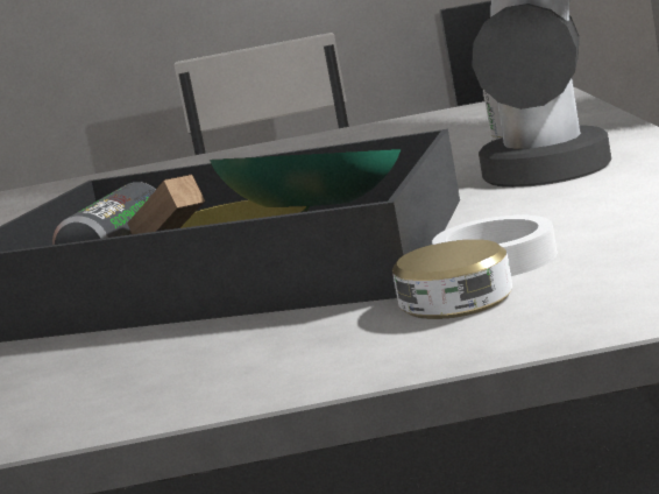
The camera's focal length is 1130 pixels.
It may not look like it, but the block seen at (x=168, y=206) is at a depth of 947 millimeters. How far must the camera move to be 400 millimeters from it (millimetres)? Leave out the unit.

547

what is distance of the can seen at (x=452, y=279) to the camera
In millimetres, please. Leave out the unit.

788

